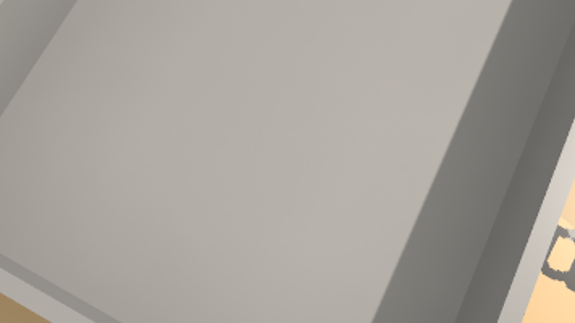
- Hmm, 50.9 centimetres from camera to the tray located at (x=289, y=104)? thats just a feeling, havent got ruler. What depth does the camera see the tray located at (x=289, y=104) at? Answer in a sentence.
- The tray located at (x=289, y=104) is at a depth of 17.6 centimetres.
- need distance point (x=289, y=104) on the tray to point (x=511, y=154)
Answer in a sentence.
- The direct distance between point (x=289, y=104) on the tray and point (x=511, y=154) works out to 6.1 centimetres.
